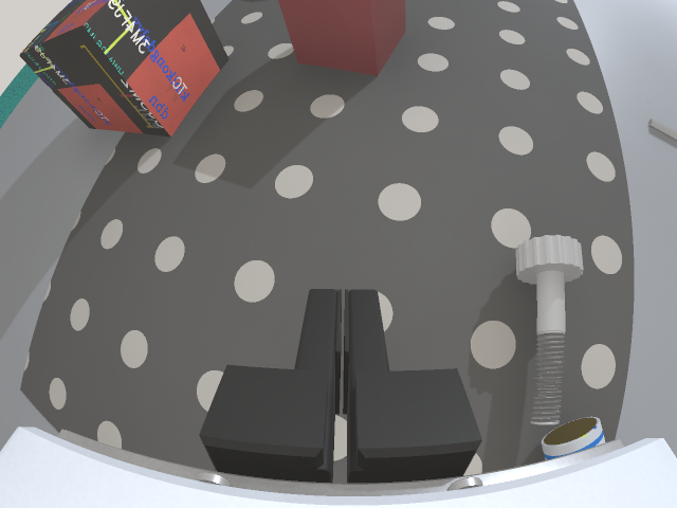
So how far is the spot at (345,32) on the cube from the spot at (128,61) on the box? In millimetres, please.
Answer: I get 104 millimeters.
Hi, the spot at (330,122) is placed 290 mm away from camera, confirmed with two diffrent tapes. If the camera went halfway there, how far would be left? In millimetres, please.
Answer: Going by the figure you gave, it's 145 millimeters.
